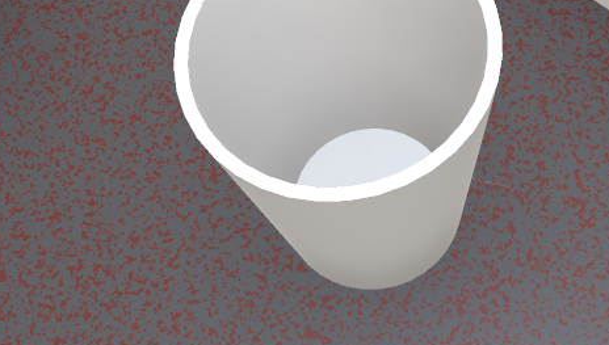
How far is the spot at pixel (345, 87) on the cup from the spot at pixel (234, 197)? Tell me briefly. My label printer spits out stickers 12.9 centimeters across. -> Roughly 4.7 centimeters.
